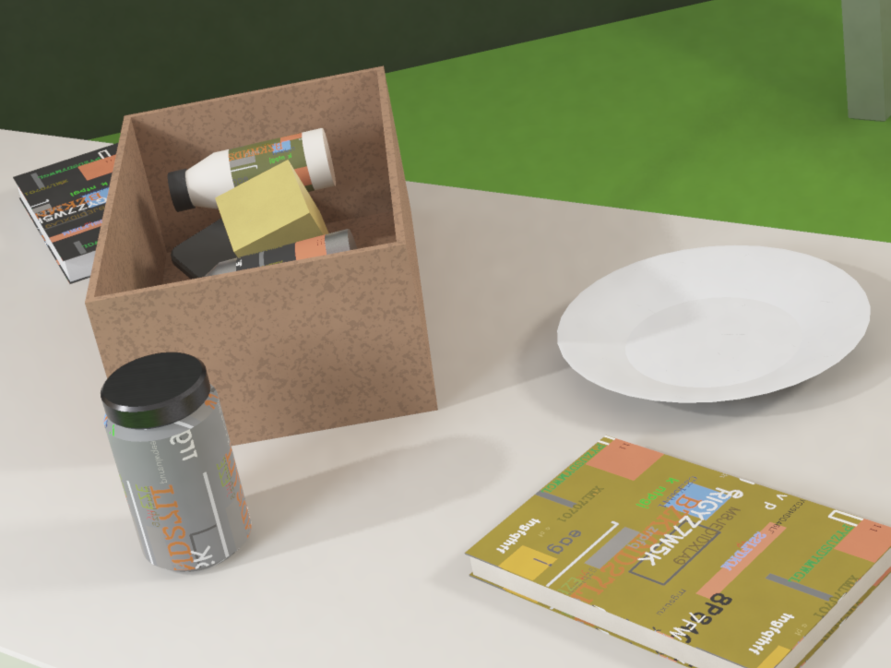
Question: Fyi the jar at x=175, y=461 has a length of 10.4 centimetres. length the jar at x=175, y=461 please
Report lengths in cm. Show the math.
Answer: True size = 10.4 cm (given)
Answer: 10.4 cm
